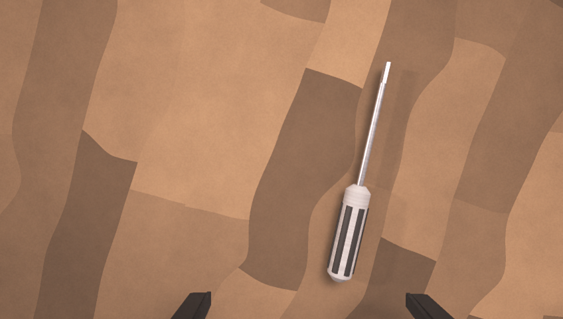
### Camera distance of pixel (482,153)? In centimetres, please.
15.6 centimeters

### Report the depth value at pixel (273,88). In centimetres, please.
15.5 centimeters

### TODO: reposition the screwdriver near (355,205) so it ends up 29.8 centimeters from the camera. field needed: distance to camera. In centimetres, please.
14.7 centimeters

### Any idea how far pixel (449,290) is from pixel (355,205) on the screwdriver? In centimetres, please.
7.2 centimeters

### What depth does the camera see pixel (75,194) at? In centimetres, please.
16.2 centimeters

